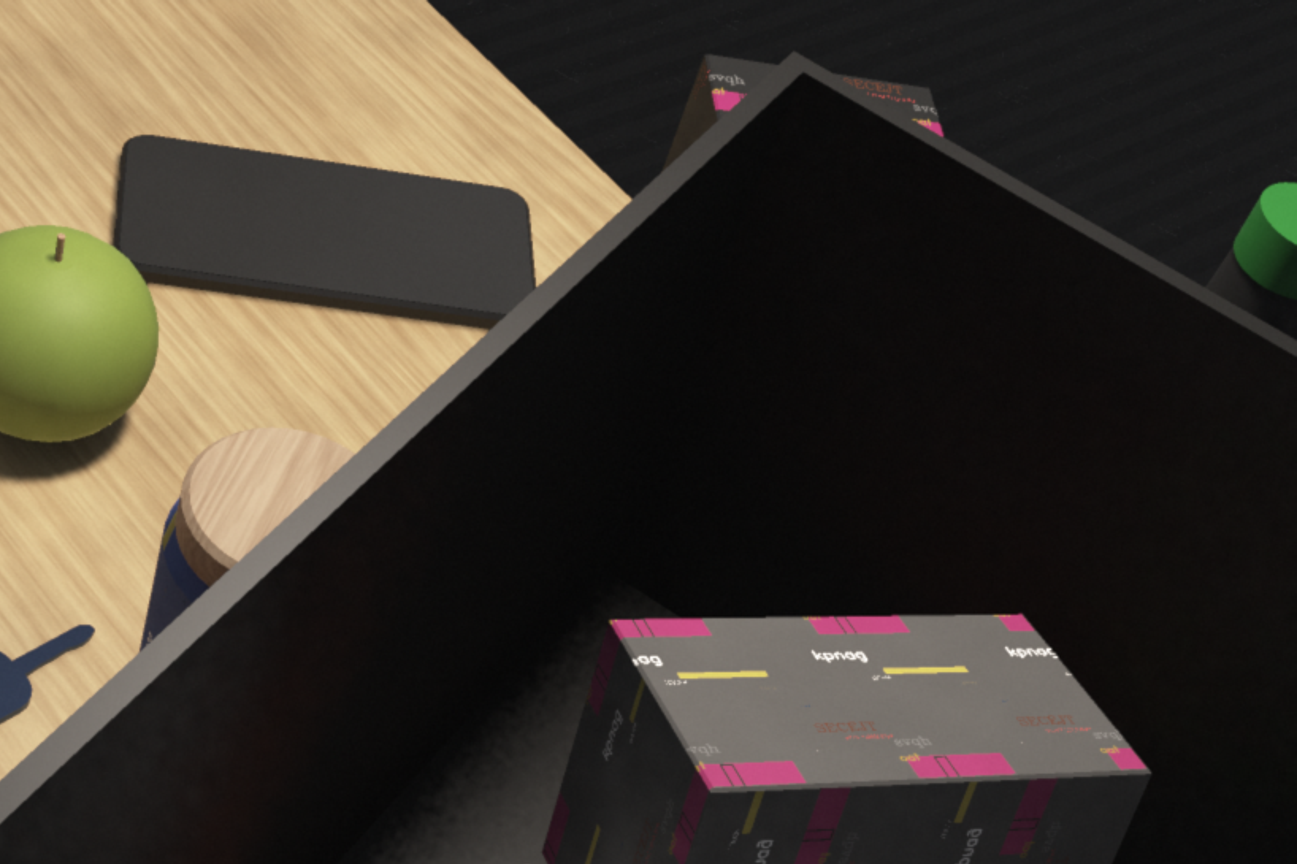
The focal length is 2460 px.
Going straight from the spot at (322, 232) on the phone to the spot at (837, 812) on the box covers 419 mm.
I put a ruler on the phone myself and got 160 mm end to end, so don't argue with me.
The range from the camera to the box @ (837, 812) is 580 mm.
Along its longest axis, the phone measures 160 mm.
